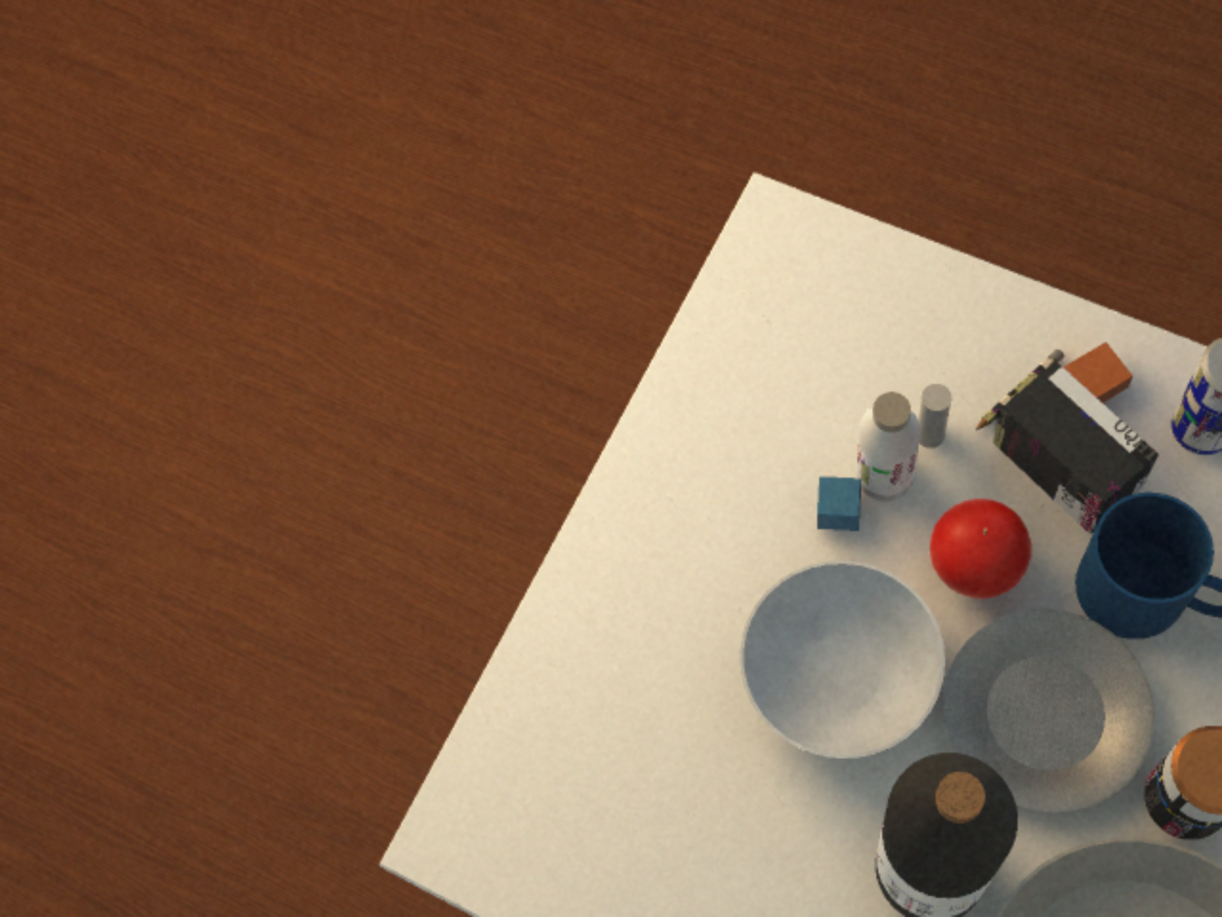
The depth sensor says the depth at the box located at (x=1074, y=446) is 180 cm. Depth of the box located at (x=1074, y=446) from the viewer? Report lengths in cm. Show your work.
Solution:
Depth ~ 180.0 cm (given)
Answer: 180.0 cm
